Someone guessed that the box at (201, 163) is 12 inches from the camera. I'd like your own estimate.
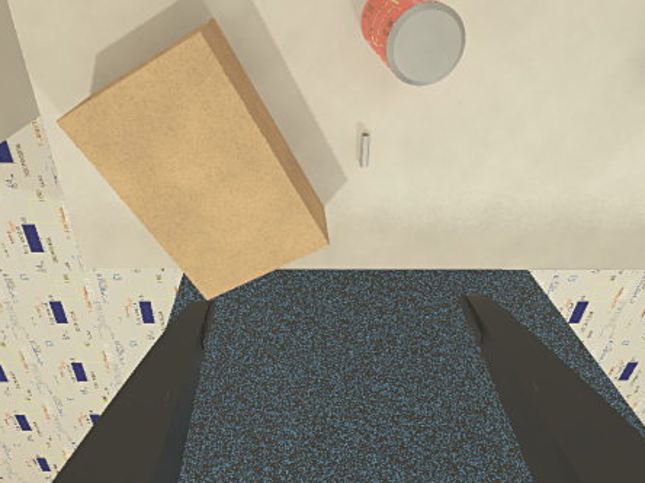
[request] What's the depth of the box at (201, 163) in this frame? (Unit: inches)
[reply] Approx. 15.7 inches.
